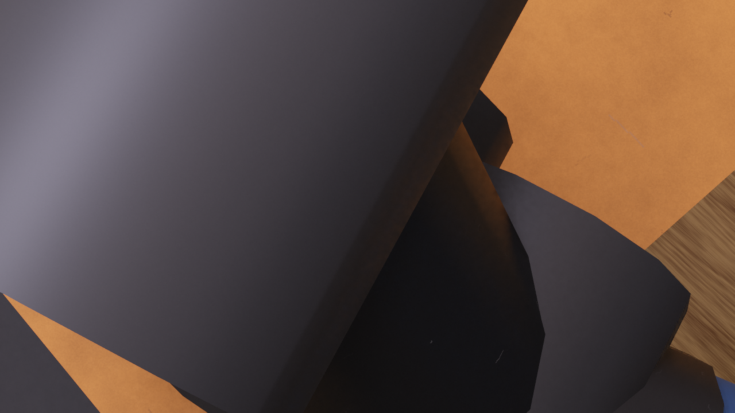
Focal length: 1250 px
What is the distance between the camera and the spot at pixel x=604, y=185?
Roughly 0.525 m.
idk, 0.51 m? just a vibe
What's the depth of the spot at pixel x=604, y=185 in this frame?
Roughly 0.525 m.
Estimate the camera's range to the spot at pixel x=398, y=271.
Roughly 0.258 m.
